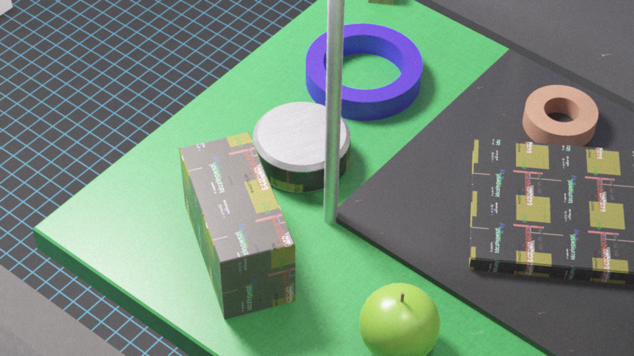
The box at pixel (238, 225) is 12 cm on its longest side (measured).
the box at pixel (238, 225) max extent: 12 cm
